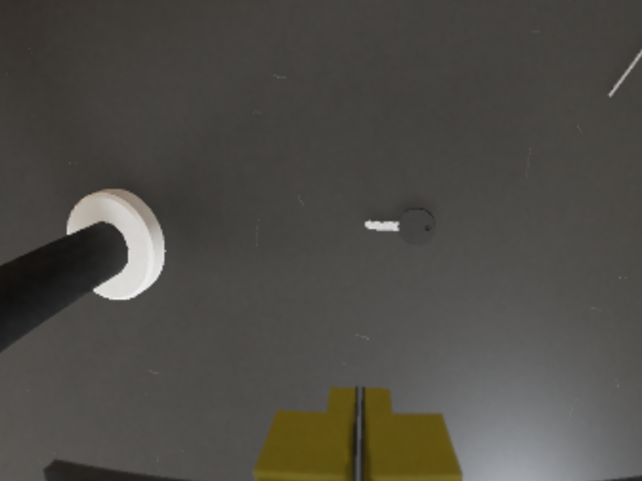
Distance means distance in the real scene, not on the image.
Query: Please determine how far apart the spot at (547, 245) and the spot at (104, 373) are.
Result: ~40.4 cm
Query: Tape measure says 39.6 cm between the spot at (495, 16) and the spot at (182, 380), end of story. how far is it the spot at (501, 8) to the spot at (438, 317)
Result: ~22.7 cm
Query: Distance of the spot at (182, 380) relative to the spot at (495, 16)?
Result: 39.6 cm
